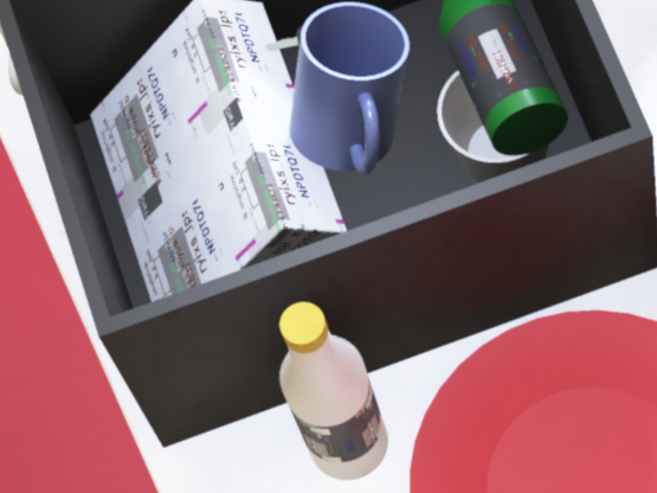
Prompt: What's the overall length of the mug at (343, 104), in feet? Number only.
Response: 0.4

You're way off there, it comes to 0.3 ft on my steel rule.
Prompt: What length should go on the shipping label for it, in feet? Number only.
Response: 0.3

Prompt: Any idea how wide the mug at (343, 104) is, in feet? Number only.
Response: 0.2

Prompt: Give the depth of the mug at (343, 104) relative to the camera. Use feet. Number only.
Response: 4.4

